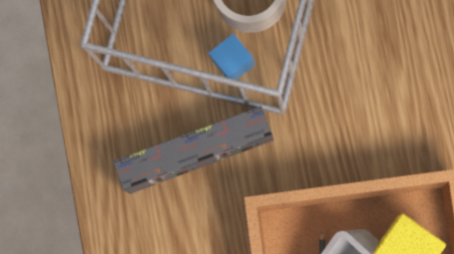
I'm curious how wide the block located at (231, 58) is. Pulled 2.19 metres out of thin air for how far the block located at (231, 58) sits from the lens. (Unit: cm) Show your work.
Depth ≈ 126.6 cm
Endpoints: (219, 69), (244, 48)
Apparent size = √((244 − 219)² + (69 − 48)²) = 33 px
Focal length ≈ 1010 px
Real size = depth × apparent size ÷ focal length = 126.6 × 33 ÷ 1010 = 4.1 cm
